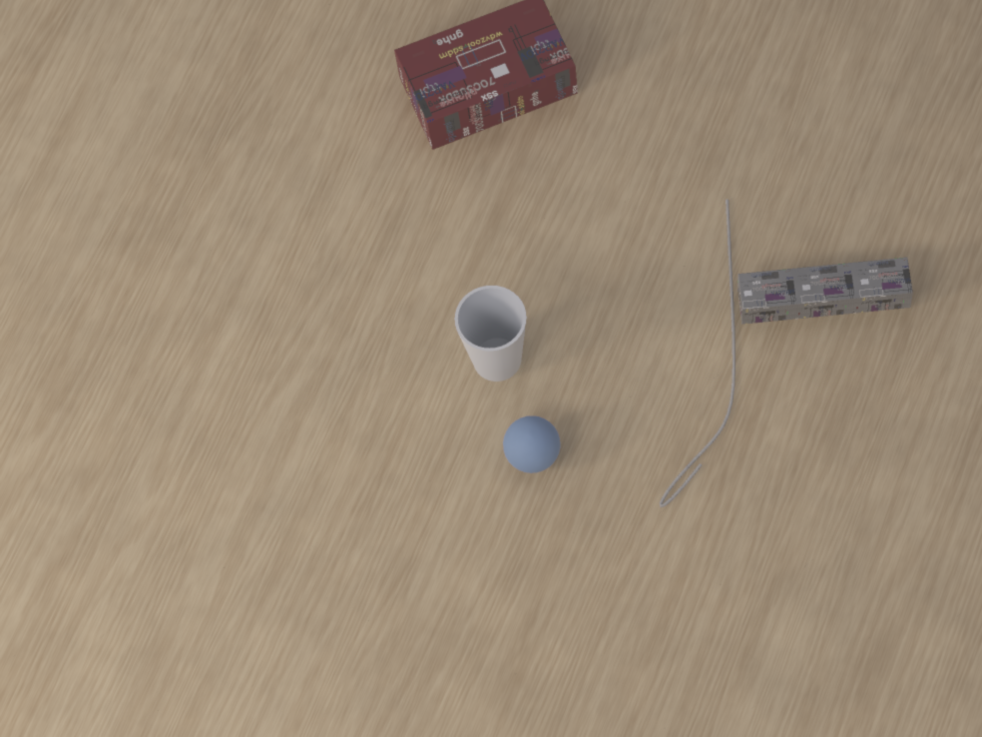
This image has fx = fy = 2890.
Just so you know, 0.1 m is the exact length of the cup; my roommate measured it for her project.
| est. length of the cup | 0.1 m |
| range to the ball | 2.9 m |
